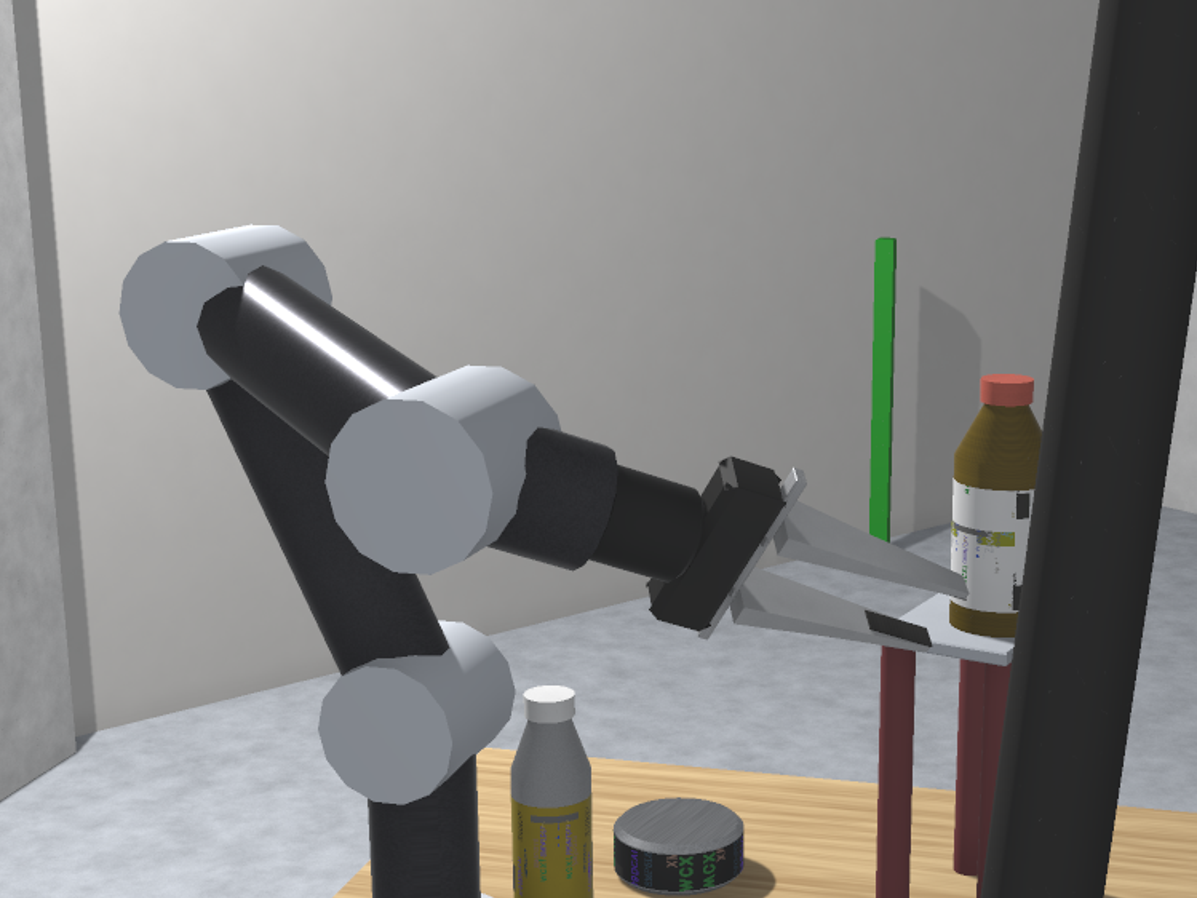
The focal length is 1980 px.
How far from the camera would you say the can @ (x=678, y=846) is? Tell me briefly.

I'd say 125.1 centimetres.

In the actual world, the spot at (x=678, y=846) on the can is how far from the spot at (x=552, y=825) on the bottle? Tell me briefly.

Estimated: 11.4 centimetres.

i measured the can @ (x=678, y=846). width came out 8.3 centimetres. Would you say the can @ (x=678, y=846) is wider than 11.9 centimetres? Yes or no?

No

